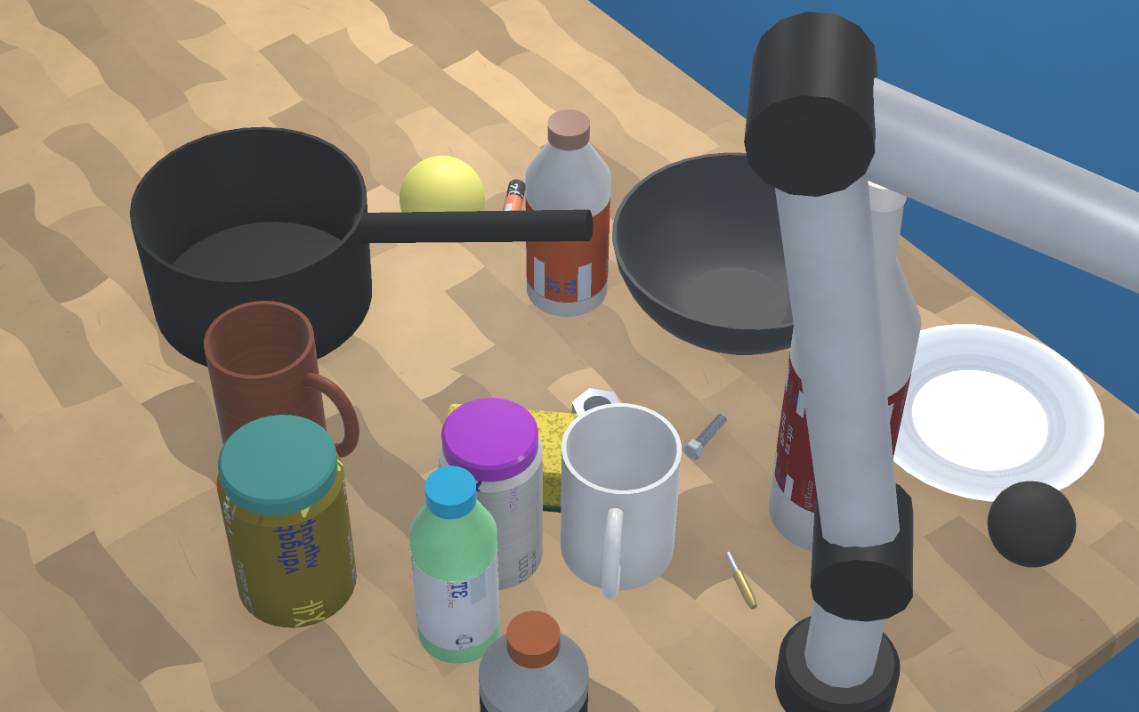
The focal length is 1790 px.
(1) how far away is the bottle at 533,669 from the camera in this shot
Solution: Approx. 39.4 inches.
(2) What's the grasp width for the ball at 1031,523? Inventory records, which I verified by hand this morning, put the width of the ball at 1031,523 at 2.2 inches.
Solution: 2.2 inches.
